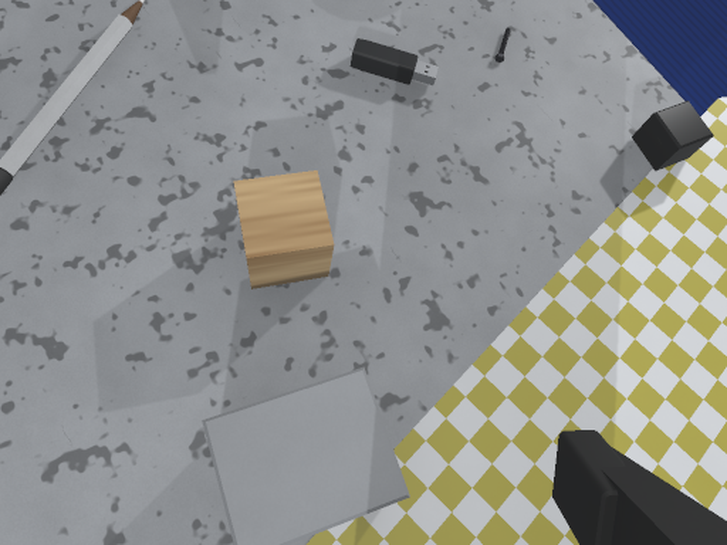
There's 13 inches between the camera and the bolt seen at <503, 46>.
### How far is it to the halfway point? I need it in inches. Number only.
6.5

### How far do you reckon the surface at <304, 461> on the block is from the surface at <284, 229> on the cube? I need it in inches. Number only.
3.6

